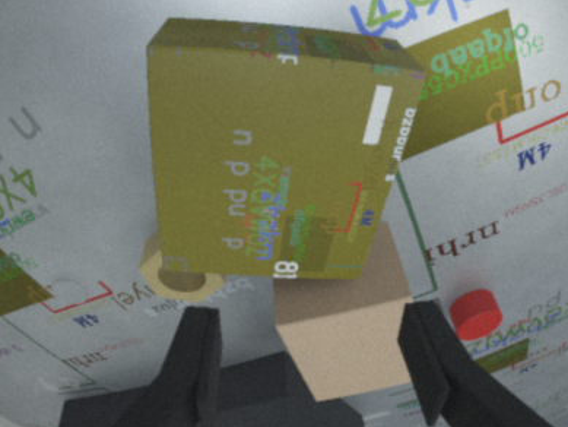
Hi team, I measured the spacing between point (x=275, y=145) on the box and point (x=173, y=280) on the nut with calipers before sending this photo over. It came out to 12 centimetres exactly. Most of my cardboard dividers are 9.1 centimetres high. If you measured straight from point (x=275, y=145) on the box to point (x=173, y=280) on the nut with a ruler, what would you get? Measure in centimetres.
12 centimetres
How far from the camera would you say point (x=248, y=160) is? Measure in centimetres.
Roughly 15.2 centimetres
